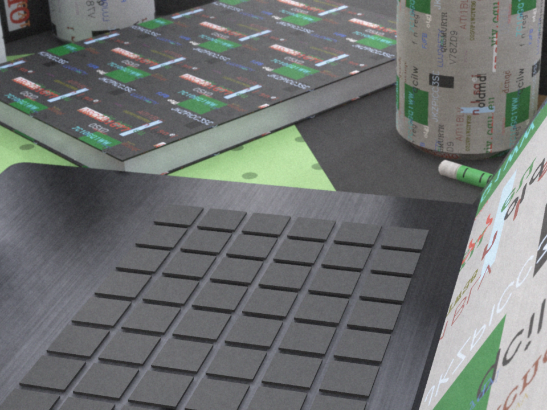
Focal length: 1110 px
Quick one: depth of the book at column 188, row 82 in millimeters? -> 591
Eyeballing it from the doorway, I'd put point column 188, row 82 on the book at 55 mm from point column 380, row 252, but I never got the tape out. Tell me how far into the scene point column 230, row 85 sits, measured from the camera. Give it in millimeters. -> 584
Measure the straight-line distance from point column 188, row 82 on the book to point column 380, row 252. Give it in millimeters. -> 205
